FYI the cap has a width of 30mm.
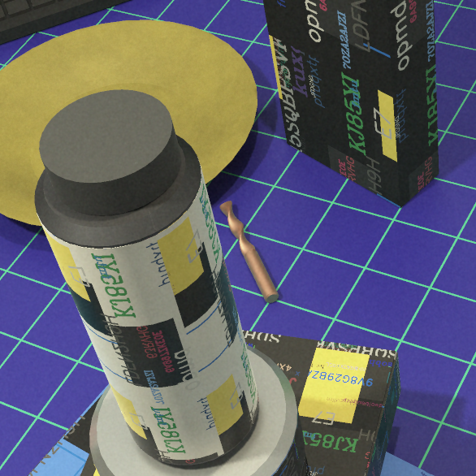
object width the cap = 30mm.
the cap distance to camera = 256mm.
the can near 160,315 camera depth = 278mm.
